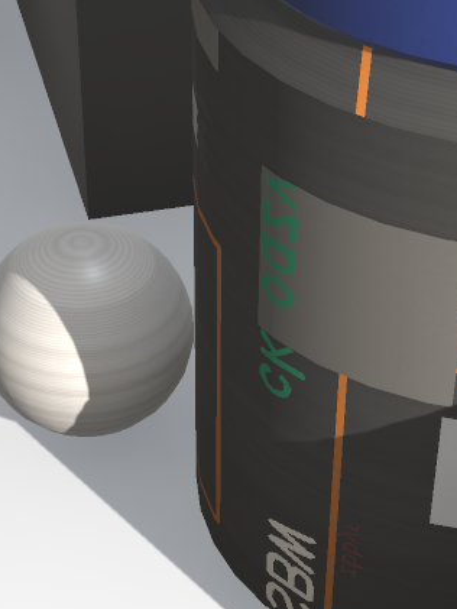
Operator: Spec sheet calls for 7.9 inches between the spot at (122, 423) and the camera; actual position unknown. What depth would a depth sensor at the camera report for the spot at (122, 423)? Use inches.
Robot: 10.3 inches.
